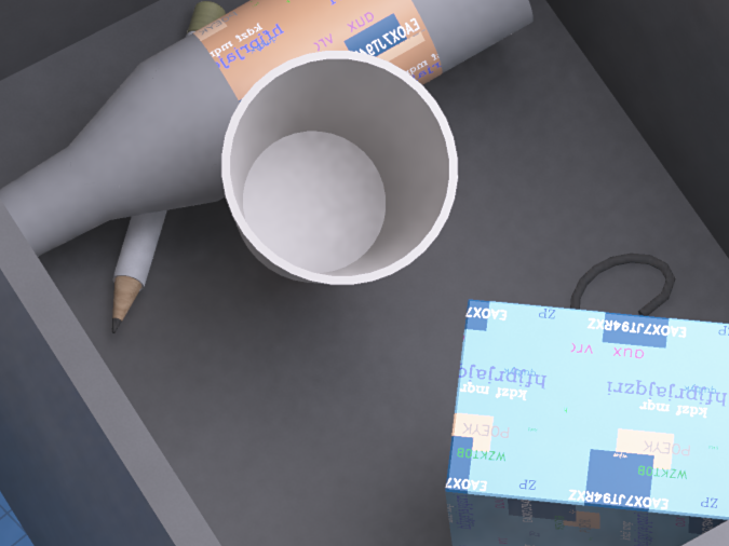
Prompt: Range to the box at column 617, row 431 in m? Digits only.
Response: 1.71

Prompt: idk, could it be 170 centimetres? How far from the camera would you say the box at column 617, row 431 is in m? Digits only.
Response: 1.71

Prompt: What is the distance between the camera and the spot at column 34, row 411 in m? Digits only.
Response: 1.71

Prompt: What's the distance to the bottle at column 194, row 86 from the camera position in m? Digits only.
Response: 1.85

